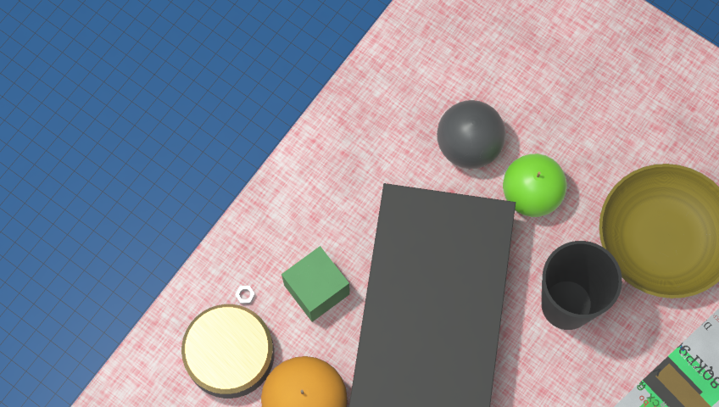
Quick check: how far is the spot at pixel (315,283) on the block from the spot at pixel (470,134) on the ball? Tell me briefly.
Close to 20cm.
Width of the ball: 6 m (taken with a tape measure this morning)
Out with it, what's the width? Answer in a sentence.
I think there's been a mix-up: it looks like 6cm, not 6 m.
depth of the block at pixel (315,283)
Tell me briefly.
Roughly 132cm.
